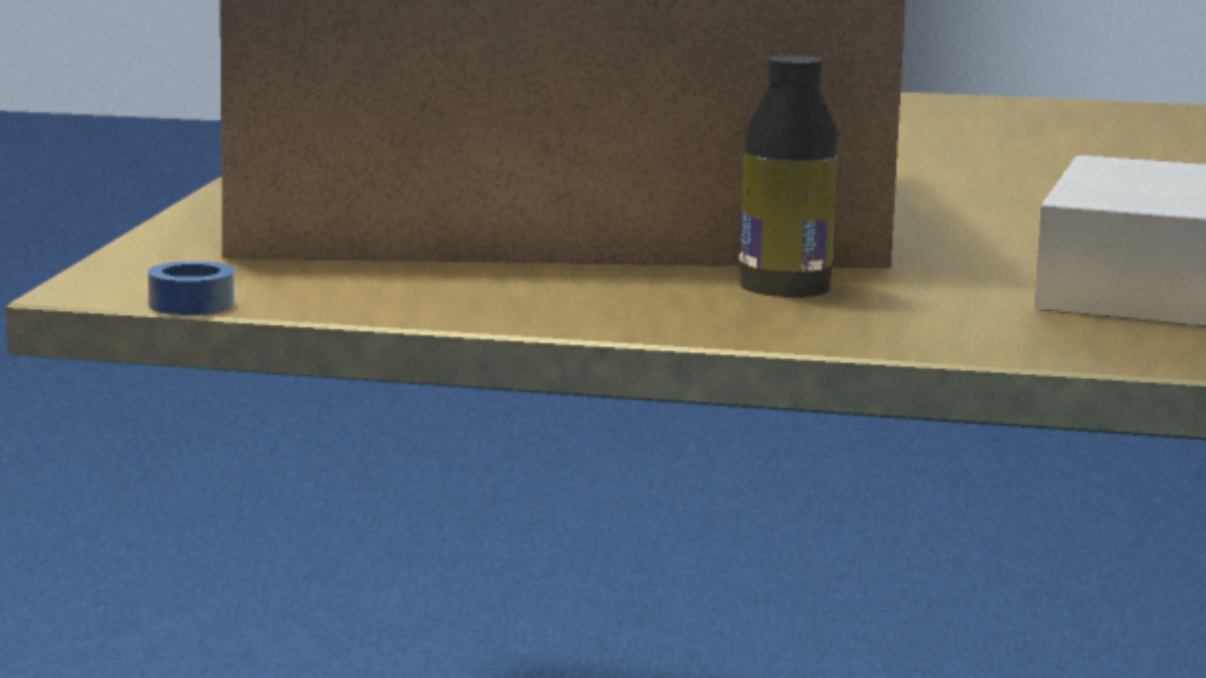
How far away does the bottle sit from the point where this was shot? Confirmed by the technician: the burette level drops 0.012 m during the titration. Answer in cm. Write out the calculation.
Actual size ≈ 13.5 cm
Edges: (784, 296), (795, 56)
Size in pixels = sqrt((795 - 784)^2 + (296 - 56)^2) = 240 px
Focal length ≈ 2170 px
Depth = focal length * actual size / size in pixels = 2170 * 13.5 / 240 = 122.1 cm
